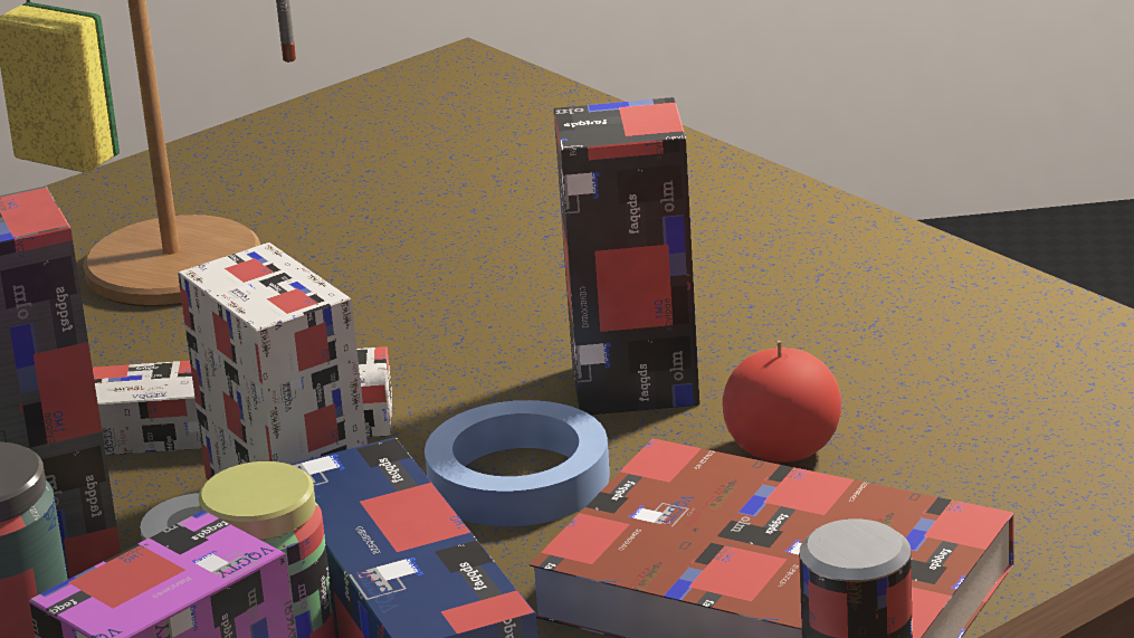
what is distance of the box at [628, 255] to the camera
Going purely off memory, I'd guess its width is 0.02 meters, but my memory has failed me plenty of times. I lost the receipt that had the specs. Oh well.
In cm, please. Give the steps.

Actual span ≈ 7.7 cm
Edge pixels: (564, 261), (691, 251)
Span in pixels = sqrt((691 - 564)^2 + (261 - 251)^2) = 127 px
Focal length ≈ 2890 px
Distance from the camera = focal length * actual span / span in pixels = 2890 * 7.7 / 127 = 175.2 cm
